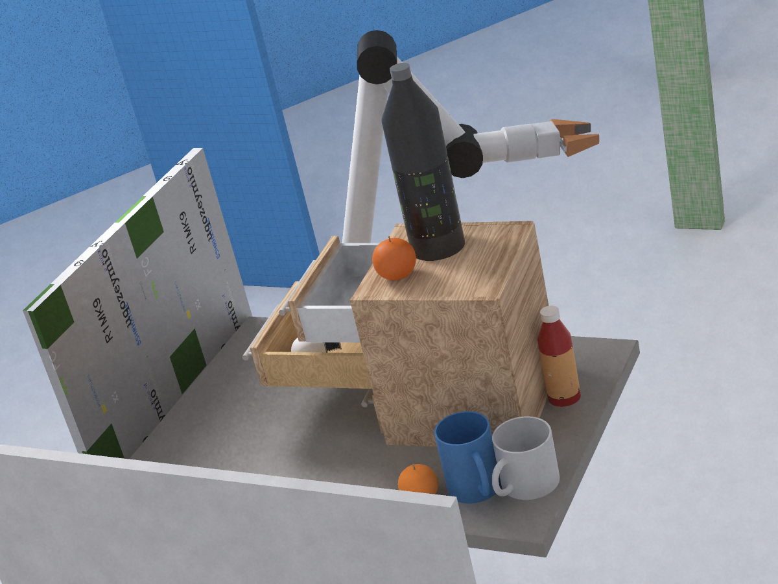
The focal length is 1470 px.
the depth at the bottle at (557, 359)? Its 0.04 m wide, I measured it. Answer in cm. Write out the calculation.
Actual size = 4.0 cm (your figure)
Endpoints: (540, 359), (573, 353)
Apparent size = √((573 − 540)² + (359 − 353)²) = 34 px
Depth = focal length × actual size ÷ apparent size = 1470 × 4.0 ÷ 34 = 172.9 cm
